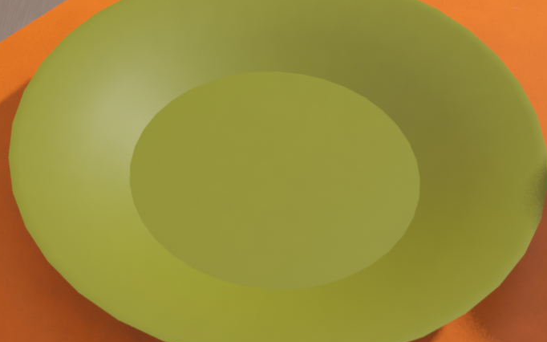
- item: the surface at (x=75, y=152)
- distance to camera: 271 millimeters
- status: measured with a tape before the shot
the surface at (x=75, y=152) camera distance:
271 millimeters.
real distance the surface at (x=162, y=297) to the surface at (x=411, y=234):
59 millimeters.
